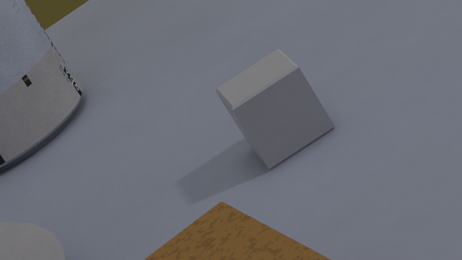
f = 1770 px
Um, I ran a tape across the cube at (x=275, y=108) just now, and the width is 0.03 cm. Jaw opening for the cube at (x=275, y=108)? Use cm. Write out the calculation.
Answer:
0.03 cm can't be right, so I'll go by the picture.
Depth ≈ 62.8 cm
Opposite edges: (240, 130), (310, 86)
Span in the image = sqrt((310 - 240)^2 + (130 - 86)^2) = 83 px
True span = depth * span in the image / focal length = 62.8 * 83 / 1770 = 2.9 cm
